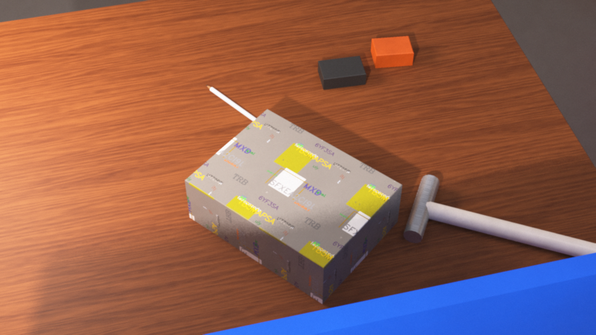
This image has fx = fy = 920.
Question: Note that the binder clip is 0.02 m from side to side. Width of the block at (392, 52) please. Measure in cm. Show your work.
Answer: Depth ≈ 153.6 cm
Edges: (372, 53), (412, 50)
Apparent span = √((412 − 372)² + (53 − 50)²) = 40 px
Real span = depth × apparent span / focal length = 153.6 × 40 / 920 = 6.7 cm
